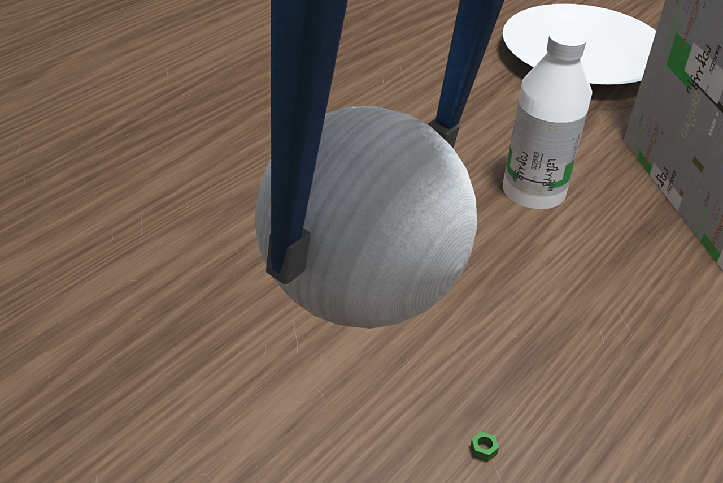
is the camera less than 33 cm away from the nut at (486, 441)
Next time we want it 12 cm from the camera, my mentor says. no
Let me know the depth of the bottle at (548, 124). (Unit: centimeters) 69.6
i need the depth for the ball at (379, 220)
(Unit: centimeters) 22.1
